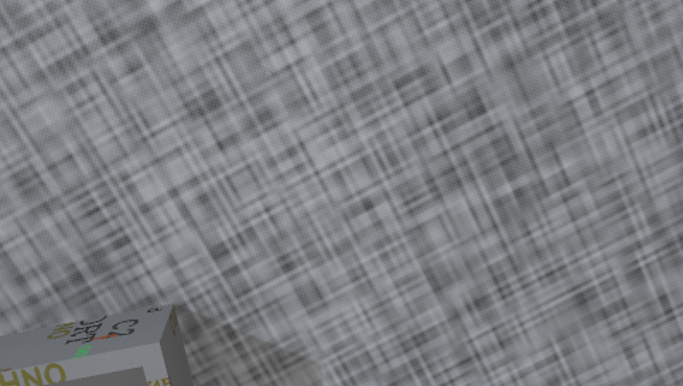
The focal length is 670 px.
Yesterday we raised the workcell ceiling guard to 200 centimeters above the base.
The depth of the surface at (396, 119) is 15 centimeters.
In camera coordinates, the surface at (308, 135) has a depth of 14.8 centimeters.
